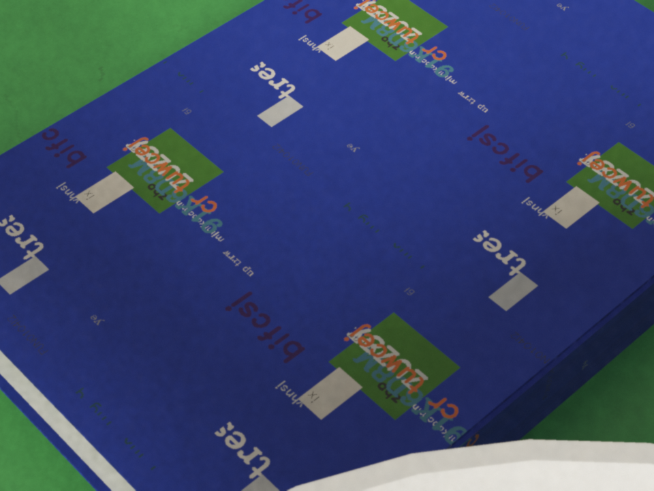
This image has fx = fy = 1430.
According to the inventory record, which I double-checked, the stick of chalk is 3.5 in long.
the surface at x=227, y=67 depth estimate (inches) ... 13
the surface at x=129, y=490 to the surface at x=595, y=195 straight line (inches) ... 5
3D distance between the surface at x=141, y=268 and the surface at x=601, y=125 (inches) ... 4
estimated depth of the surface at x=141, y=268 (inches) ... 11
